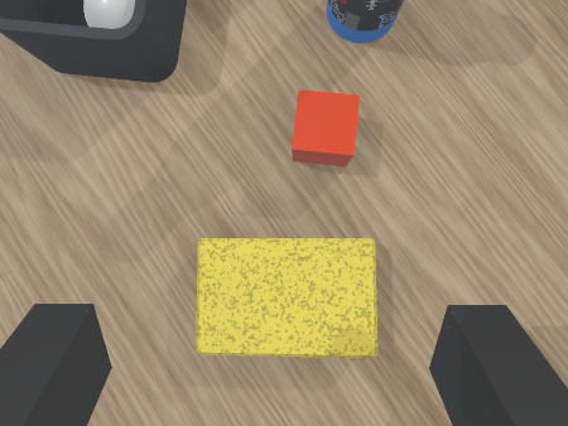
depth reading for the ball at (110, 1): 0.209 m
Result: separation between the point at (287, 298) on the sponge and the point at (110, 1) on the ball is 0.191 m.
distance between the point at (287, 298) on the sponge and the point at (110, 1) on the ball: 0.191 m
